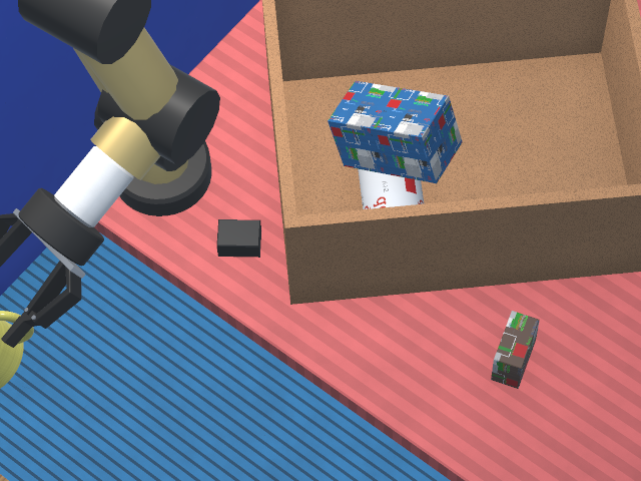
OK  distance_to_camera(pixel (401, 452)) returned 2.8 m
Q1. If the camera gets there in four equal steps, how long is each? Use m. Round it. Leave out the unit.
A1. 0.7

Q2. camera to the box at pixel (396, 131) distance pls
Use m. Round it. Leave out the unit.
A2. 2

